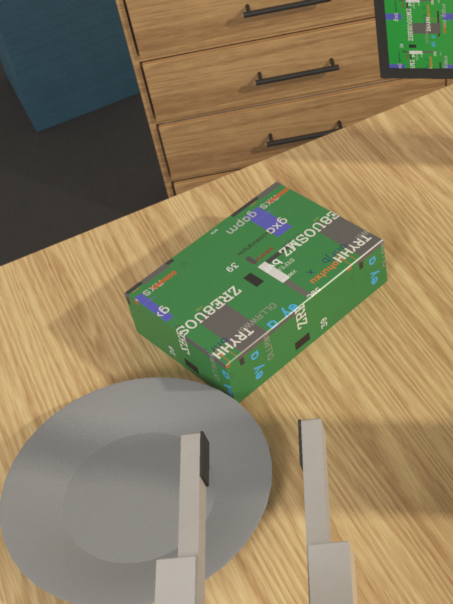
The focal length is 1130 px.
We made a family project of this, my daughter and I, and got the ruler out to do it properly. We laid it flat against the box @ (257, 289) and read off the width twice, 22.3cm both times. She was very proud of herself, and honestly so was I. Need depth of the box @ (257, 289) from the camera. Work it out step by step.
Physical size ≈ 22.3 cm (your figure)
Endpoints: (171, 356), (340, 217)
Apparent size = √((340 - 171)² + (356 - 217)²) = 219 px
Depth = focal length · physical size / apparent size = 1130 · 22.3 / 219 = 115.1 cm
